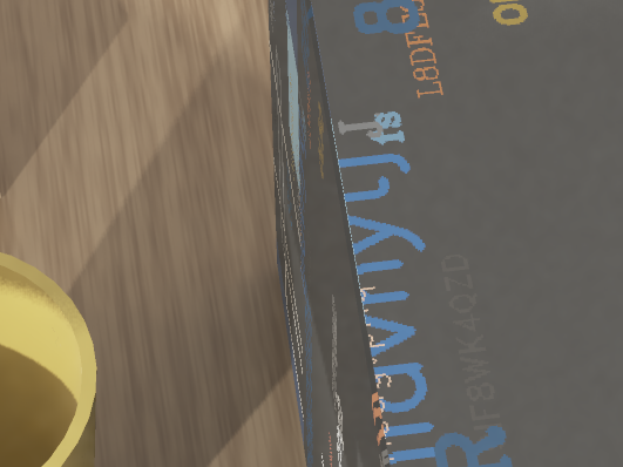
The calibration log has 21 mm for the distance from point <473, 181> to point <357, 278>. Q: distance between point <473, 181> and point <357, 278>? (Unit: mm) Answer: 21 mm.
